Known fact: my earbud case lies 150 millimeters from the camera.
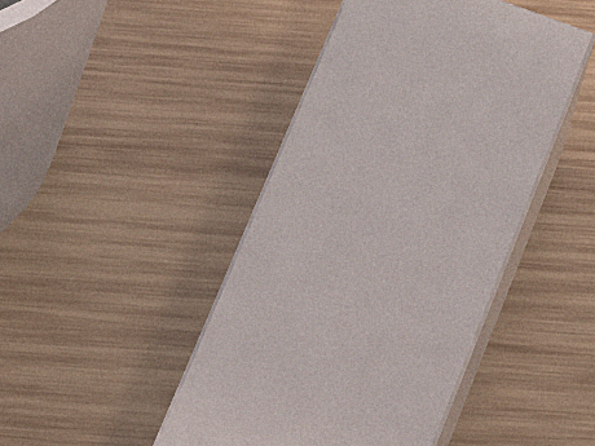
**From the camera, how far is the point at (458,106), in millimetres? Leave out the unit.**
606

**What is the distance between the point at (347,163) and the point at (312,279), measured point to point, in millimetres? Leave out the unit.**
20

